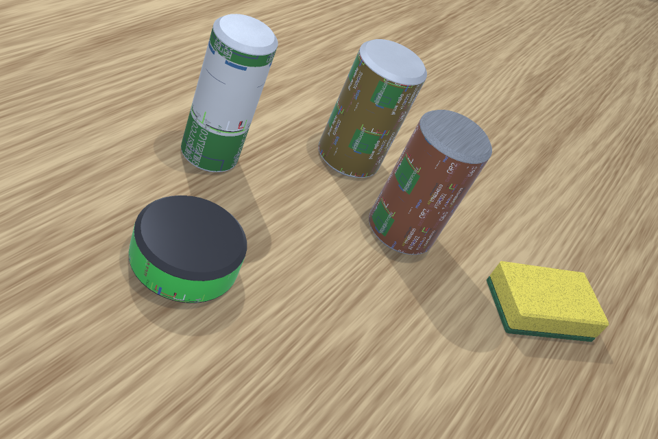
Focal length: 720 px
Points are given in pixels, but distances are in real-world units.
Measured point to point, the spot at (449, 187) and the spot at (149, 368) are 27.8 centimeters apart.
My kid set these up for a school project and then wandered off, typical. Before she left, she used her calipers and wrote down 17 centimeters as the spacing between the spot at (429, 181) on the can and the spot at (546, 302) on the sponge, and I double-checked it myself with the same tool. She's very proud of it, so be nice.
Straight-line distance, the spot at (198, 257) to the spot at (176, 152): 17.2 centimeters.
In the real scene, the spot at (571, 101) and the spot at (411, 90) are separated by 49.3 centimeters, point to point.
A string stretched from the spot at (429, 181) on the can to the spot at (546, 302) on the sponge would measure 17 centimeters.
